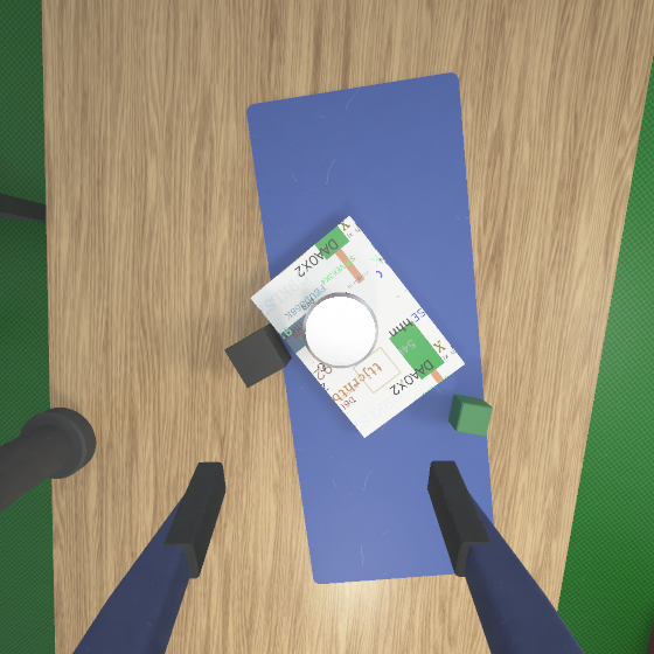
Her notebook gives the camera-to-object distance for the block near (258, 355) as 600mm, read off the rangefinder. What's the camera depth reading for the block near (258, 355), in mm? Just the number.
600
